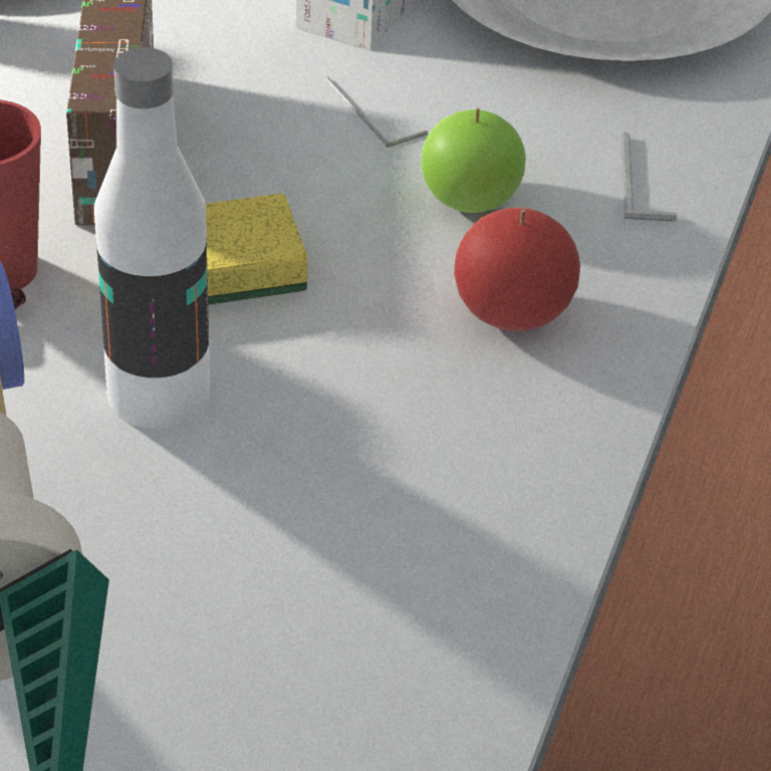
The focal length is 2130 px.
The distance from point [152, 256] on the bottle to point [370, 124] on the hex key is 13.4 inches.
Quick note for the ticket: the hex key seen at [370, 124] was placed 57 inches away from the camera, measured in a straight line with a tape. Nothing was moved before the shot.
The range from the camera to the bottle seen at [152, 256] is 45.2 inches.
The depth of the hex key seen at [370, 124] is 57 inches.
